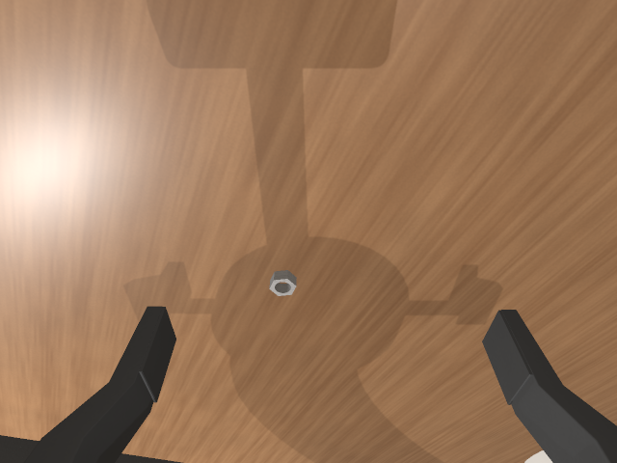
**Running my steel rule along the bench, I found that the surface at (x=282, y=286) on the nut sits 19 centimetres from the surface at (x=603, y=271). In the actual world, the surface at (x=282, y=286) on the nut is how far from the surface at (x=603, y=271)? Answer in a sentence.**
It comes to 19 centimetres.

